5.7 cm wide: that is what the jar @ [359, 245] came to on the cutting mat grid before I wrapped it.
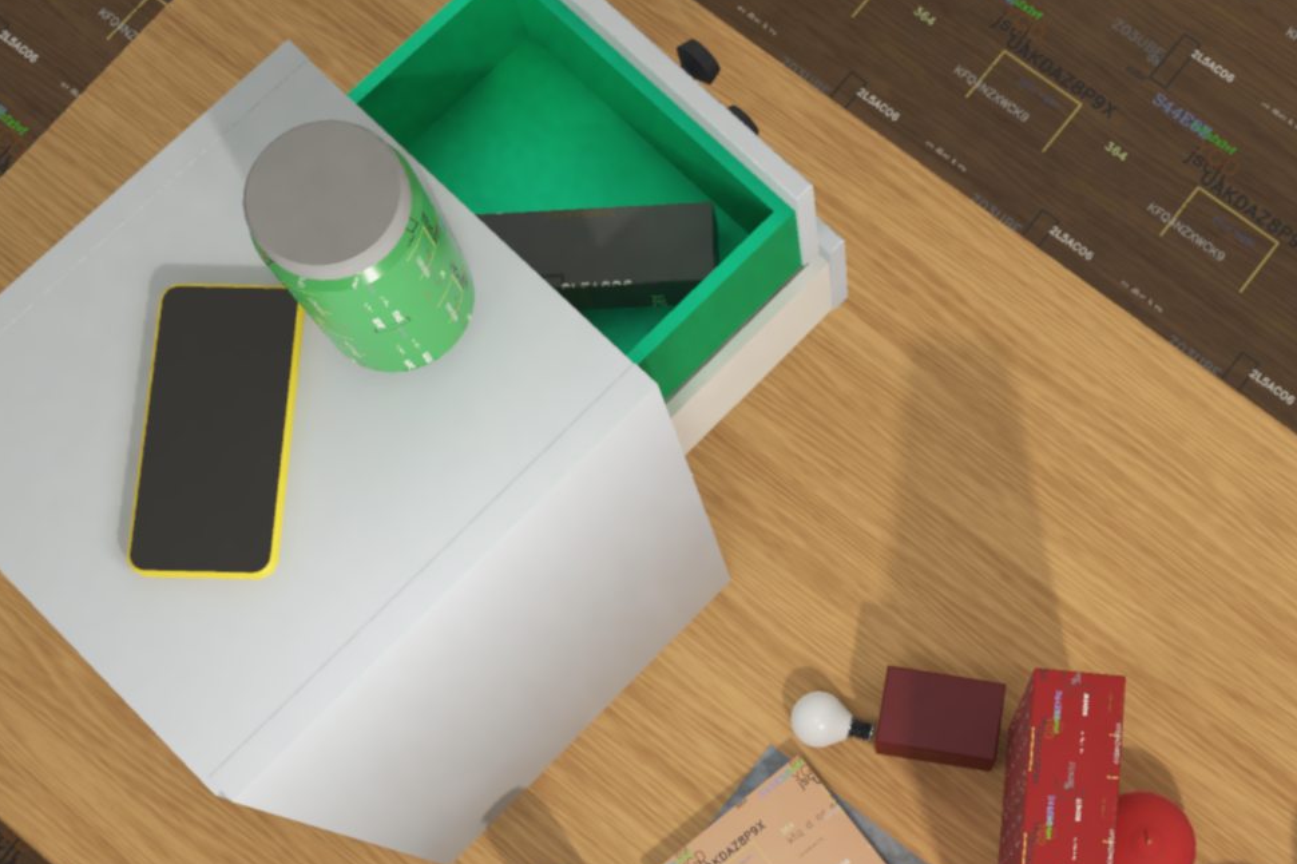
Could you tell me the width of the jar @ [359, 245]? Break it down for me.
True size = 5.7 cm (given)
So the width is 5.7 cm.
